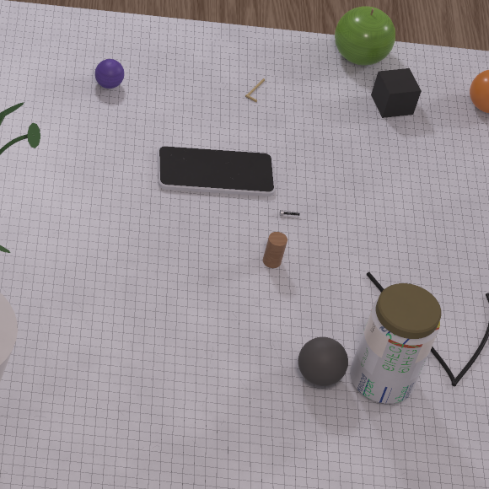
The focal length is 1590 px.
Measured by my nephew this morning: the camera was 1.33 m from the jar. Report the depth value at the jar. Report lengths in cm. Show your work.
Distance = 133.0 cm (as stated)
No estimate is needed, so the answer is 133.0 cm.
